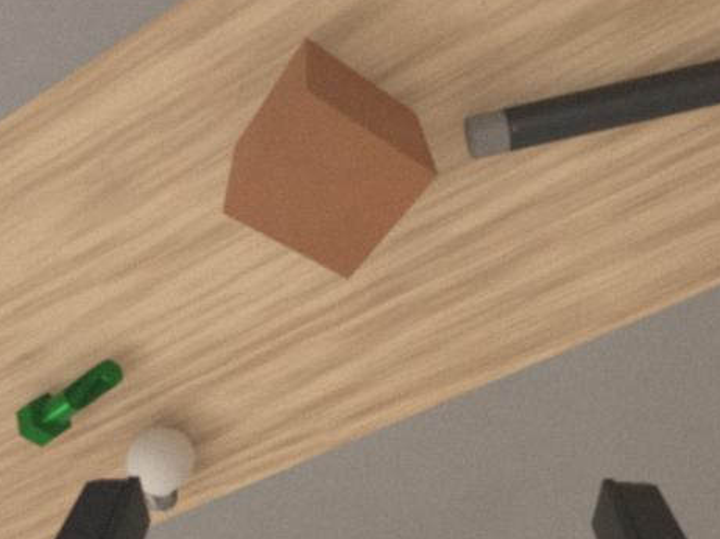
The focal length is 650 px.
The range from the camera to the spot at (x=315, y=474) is 331 mm.
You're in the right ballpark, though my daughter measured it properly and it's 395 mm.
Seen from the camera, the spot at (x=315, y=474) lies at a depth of 395 mm.
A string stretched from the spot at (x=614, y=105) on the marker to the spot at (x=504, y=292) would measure 106 mm.
